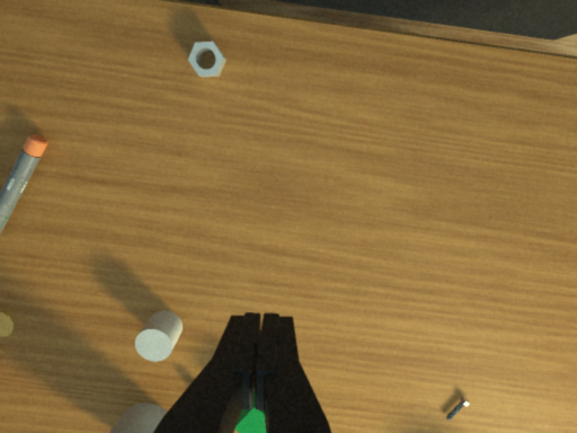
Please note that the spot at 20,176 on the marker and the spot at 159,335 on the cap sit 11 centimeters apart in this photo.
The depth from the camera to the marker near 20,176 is 18.9 centimeters.
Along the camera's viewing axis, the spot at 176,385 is 23.2 centimeters out.
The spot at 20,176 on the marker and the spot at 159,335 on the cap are 11 centimeters apart.
